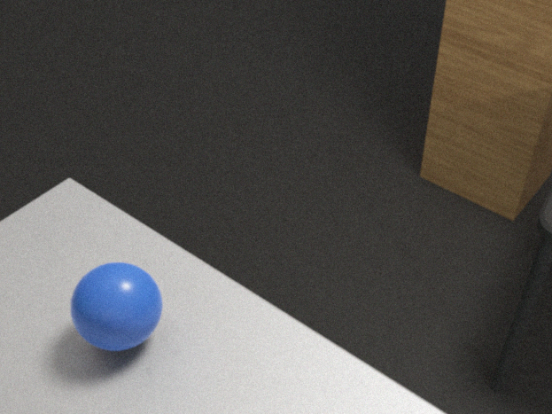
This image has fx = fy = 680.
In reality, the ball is 0.039 metres wide.
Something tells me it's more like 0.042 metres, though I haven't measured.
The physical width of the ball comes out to 0.039 metres.
